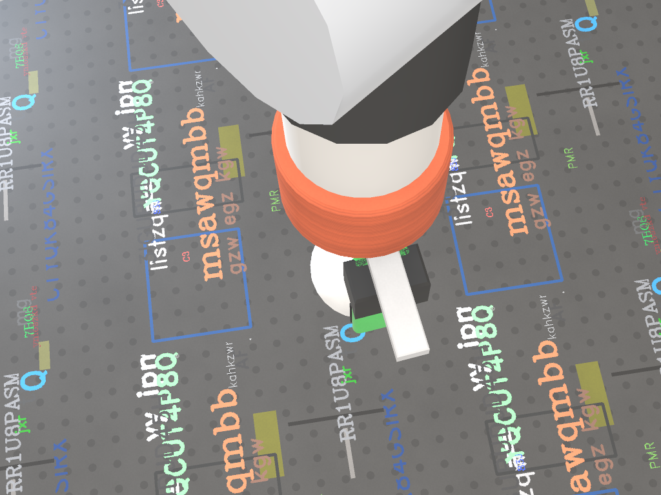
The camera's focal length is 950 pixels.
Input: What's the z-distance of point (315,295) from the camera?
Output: 526 millimetres or so.
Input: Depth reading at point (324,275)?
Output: I'd estimate 394 millimetres.
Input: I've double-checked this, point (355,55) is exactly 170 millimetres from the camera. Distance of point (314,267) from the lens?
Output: Depth: 399 millimetres.
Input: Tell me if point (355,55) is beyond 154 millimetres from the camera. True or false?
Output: True.
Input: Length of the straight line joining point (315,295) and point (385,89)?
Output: I get 309 millimetres.
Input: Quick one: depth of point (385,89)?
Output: 224 millimetres from the camera.
